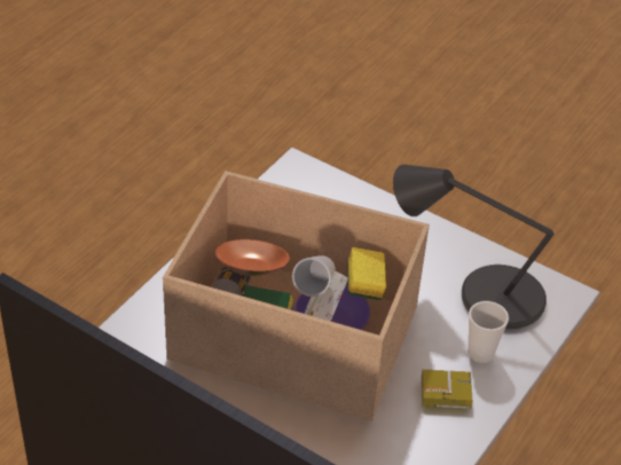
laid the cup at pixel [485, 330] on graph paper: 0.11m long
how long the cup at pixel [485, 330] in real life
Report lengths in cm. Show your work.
Actual size ~ 11.0 cm (given)
No estimate is needed, so the answer is 11.0 cm.
